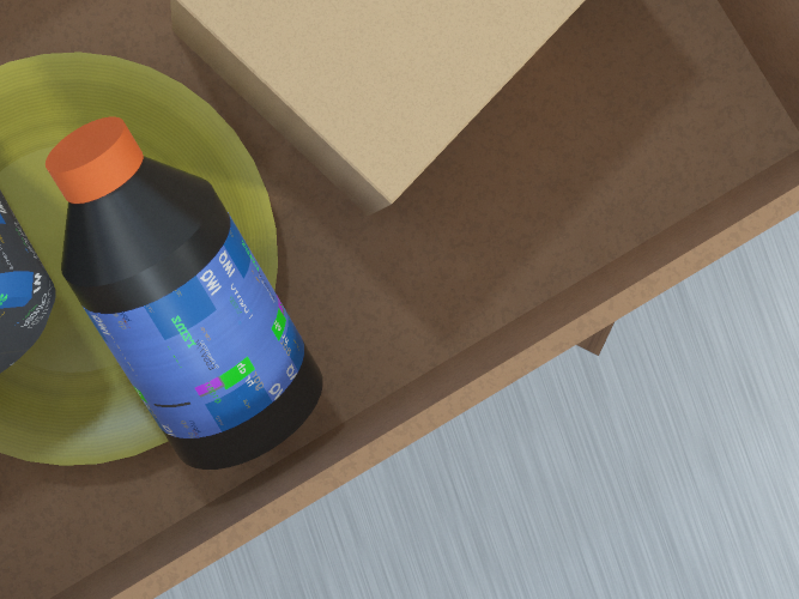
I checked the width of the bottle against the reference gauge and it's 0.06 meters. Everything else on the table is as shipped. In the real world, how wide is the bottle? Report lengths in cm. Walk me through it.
True size ≈ 6.0 cm, as given
There's nothing to calculate: the width is 6.0 cm.
